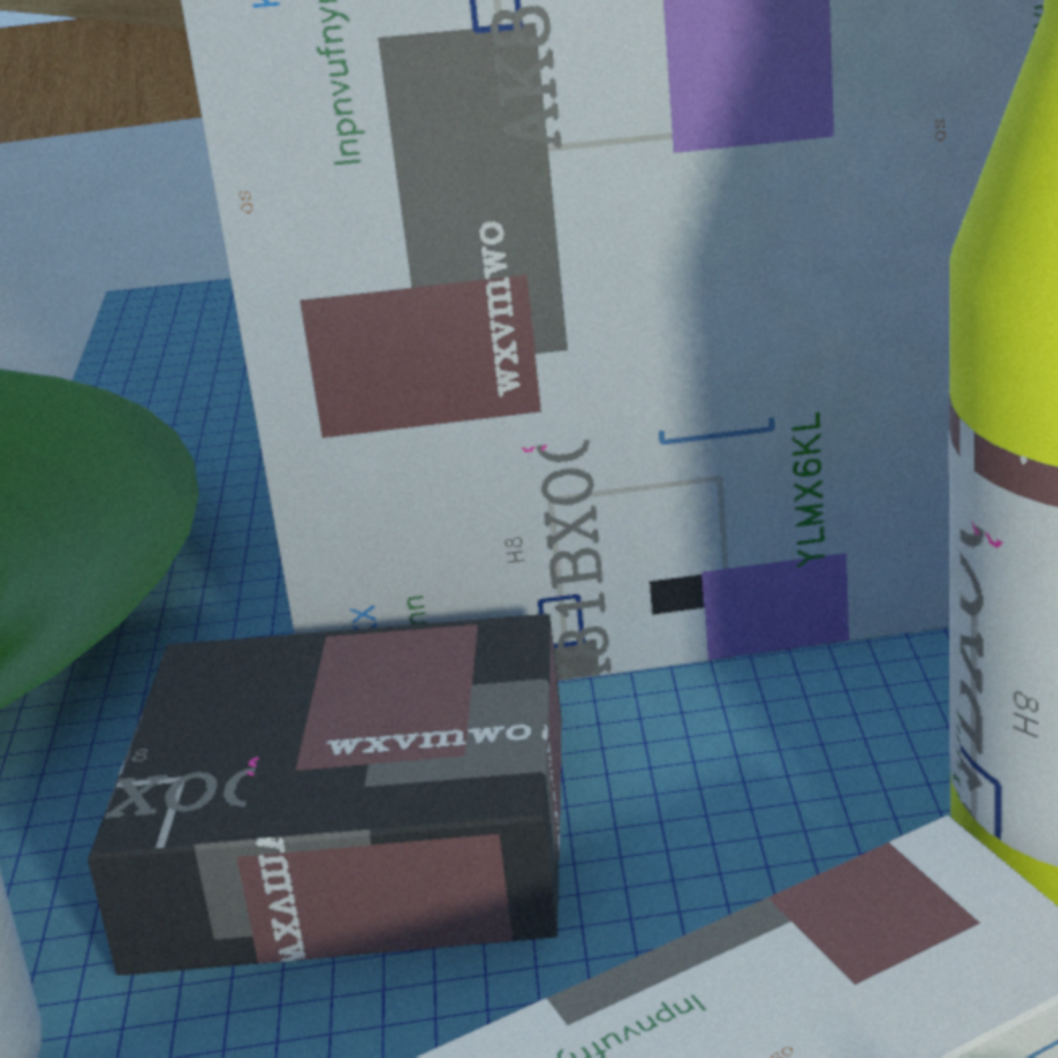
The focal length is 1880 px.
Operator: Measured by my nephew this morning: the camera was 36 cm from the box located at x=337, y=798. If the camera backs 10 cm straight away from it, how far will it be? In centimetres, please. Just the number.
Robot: 46
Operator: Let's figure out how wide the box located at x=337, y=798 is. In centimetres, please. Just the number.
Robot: 8.7
